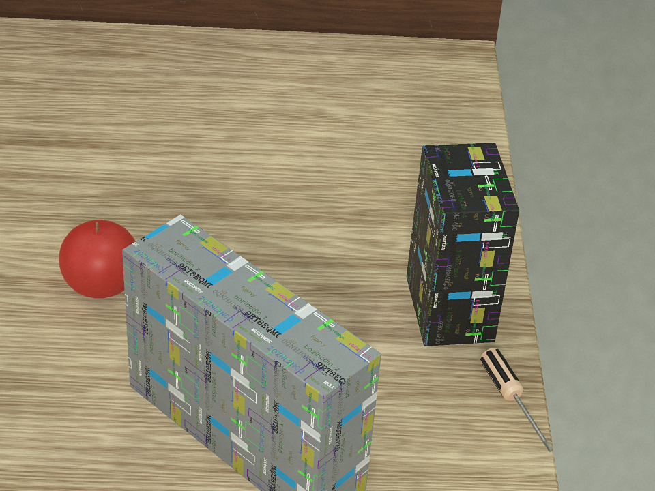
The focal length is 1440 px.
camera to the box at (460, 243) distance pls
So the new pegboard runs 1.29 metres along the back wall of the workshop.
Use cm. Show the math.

Physical size ≈ 18.3 cm
Edges: (450, 344), (475, 143)
Size in pixels = √((475 − 450)² + (344 − 143)²) = 203 px
Depth = focal length × physical size / size in pixels = 1440 × 18.3 / 203 = 129.8 cm
